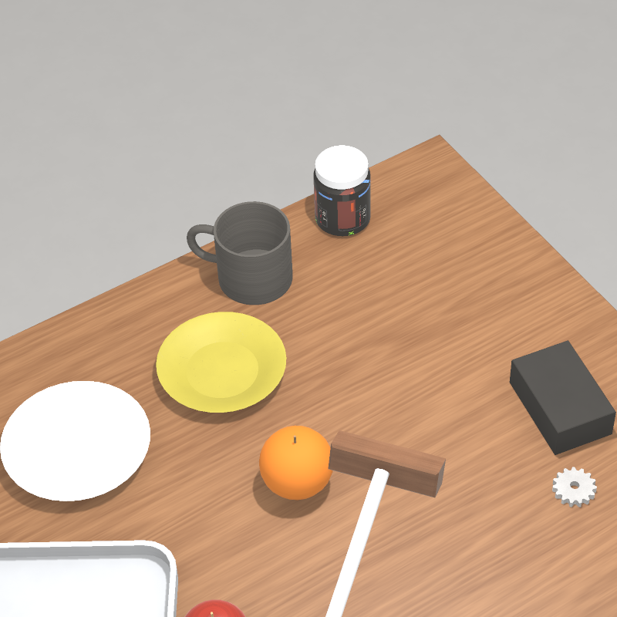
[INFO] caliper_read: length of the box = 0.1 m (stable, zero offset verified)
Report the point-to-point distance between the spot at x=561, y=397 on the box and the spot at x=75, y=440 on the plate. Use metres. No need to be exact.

0.5

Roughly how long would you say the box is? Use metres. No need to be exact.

0.1

